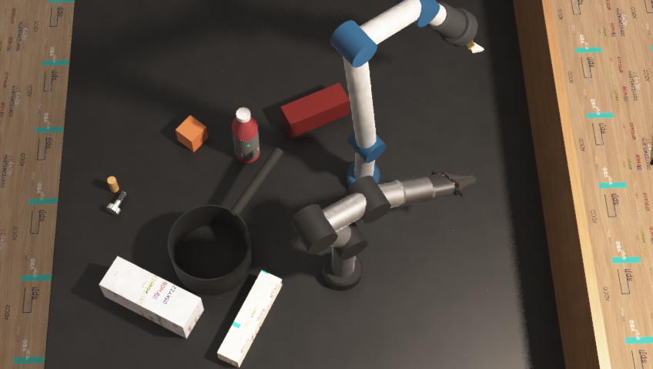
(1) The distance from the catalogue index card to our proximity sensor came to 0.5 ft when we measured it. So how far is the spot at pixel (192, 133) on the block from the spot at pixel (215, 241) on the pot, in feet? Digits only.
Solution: 0.8
